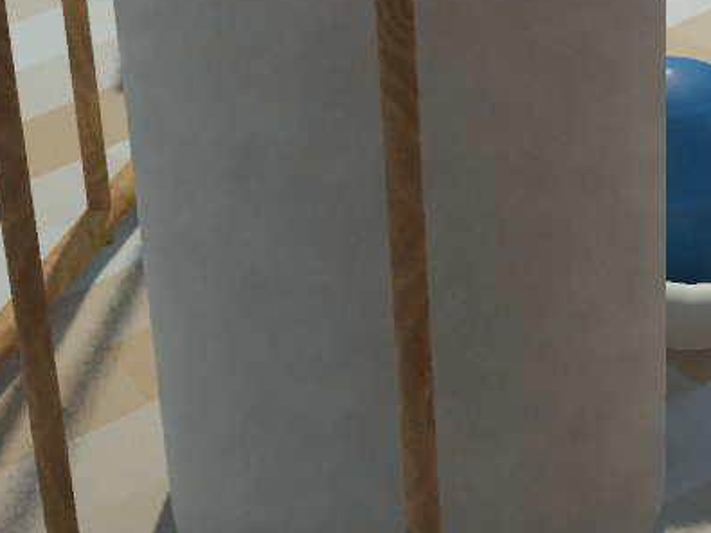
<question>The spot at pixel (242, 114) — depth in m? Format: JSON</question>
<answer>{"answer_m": 0.351}</answer>
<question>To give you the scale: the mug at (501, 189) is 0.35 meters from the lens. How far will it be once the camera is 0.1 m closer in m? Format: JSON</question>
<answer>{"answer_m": 0.25}</answer>
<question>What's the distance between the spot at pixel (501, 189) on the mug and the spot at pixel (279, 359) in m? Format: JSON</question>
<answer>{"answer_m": 0.04}</answer>
